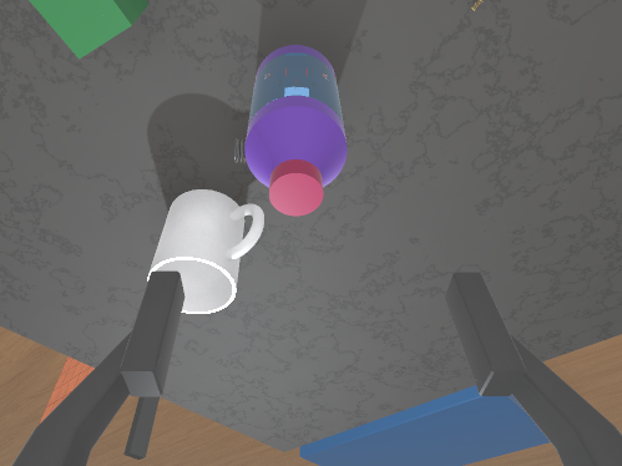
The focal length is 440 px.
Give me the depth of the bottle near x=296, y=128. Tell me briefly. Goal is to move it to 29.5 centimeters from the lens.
24.9 centimeters from the camera.

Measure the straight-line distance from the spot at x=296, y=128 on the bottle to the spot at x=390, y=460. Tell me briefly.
194.3 centimeters

